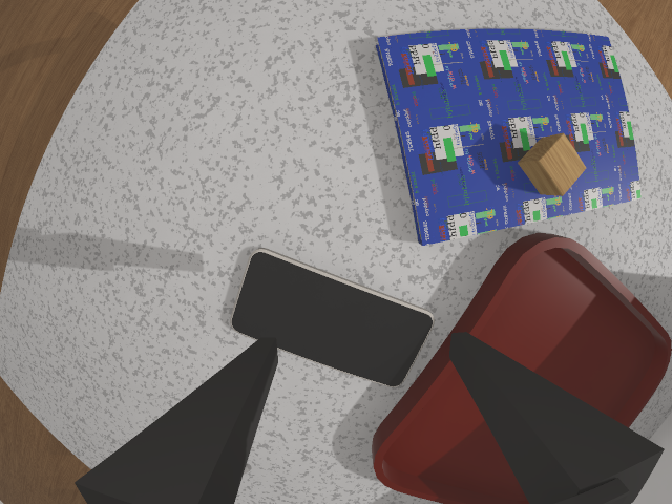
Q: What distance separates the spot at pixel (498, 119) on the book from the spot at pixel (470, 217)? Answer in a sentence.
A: The direct distance between the spot at pixel (498, 119) on the book and the spot at pixel (470, 217) works out to 7.7 centimetres.
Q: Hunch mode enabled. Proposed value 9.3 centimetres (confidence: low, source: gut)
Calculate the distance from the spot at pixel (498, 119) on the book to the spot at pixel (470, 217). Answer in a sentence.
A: The Euclidean distance from the spot at pixel (498, 119) on the book to the spot at pixel (470, 217) measures 7.7 centimetres.
